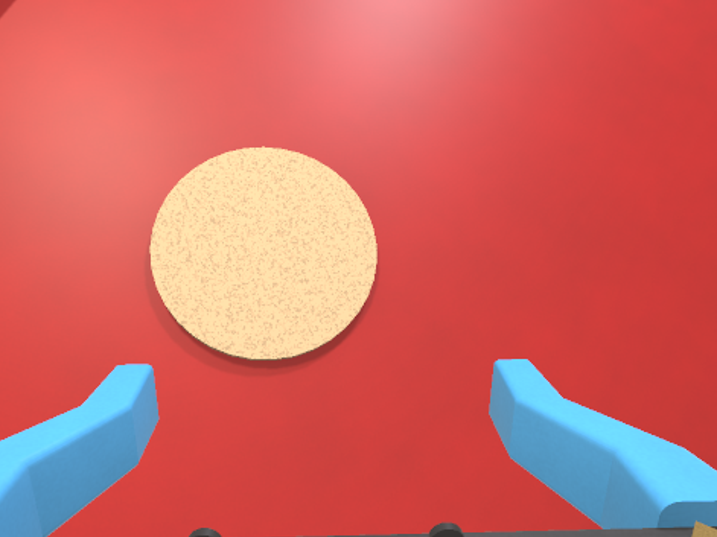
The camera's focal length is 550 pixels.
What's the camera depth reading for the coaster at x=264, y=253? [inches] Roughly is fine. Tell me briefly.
The distance between the lens and the coaster at x=264, y=253 is 8 inches.
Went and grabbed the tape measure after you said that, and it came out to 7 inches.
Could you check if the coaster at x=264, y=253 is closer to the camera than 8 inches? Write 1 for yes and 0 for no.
1
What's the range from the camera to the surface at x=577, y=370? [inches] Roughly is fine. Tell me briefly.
The distance from the camera to the surface at x=577, y=370 is 8 inches.
